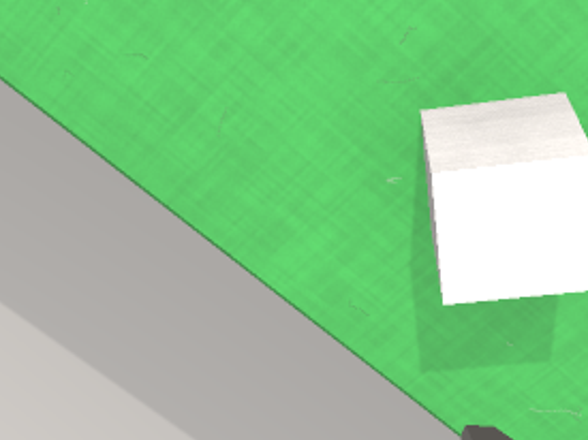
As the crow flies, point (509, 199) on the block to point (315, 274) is 7 centimetres.
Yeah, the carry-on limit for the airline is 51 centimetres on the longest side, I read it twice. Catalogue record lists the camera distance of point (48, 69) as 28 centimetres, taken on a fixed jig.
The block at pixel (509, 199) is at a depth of 25 centimetres.
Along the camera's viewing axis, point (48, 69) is 28 centimetres out.
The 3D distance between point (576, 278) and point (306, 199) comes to 7 centimetres.
